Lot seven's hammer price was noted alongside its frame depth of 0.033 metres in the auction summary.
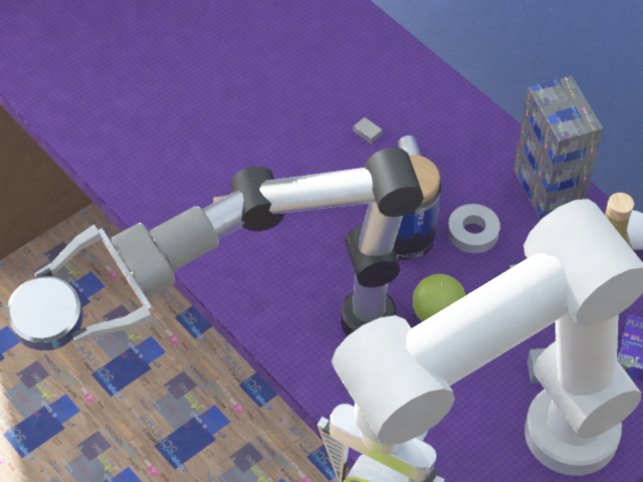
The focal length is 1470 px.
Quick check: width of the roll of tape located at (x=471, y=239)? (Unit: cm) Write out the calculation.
Depth ≈ 201.0 cm
Opposite edges: (448, 228), (498, 228)
Apparent size = 498 − 448 = 50 px
Physical size = depth × apparent size / focal length = 201.0 × 50 / 1470 = 6.8 cm
